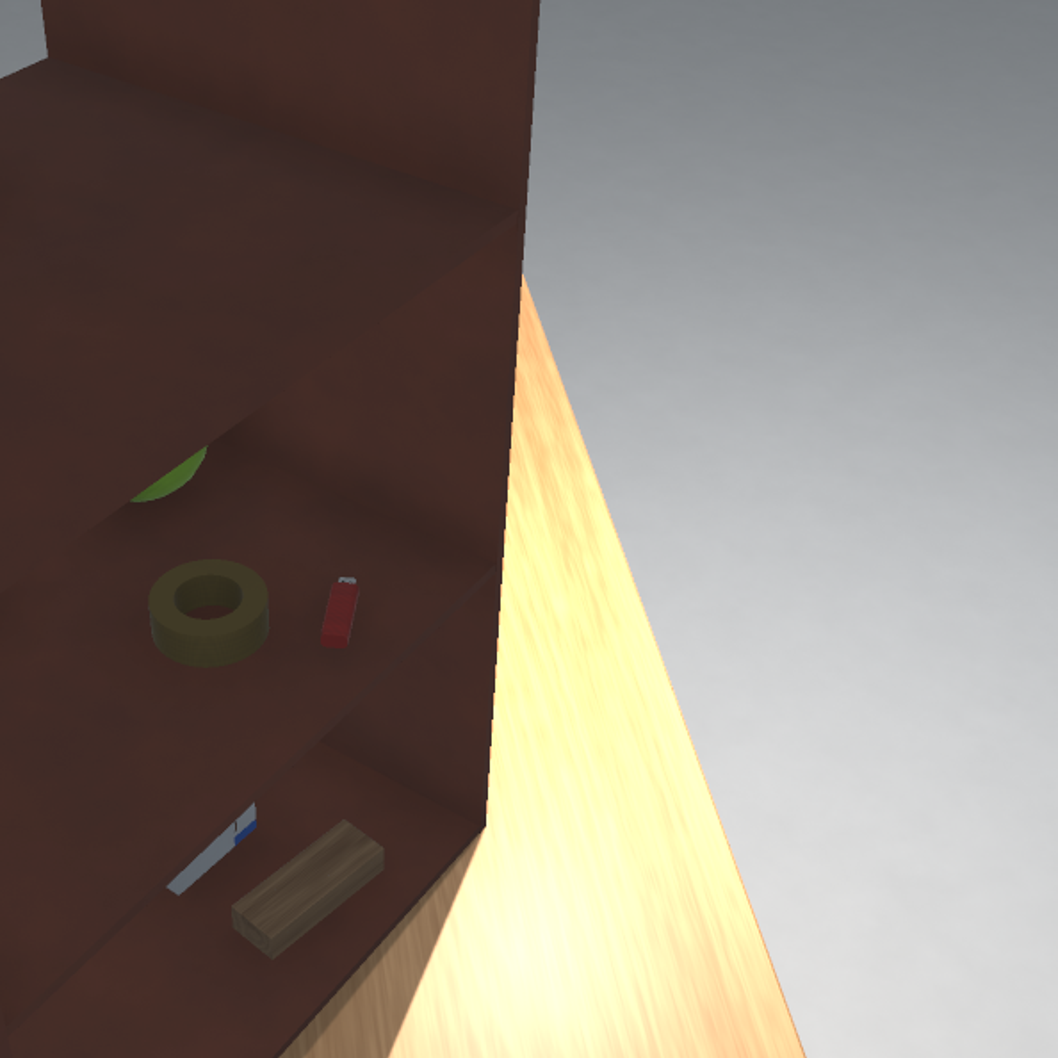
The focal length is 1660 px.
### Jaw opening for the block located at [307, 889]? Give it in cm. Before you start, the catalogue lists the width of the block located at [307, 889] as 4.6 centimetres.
4.6 centimeters.

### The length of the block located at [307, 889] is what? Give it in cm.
~11.8 centimeters.

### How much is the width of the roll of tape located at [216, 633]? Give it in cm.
~7.2 centimeters.

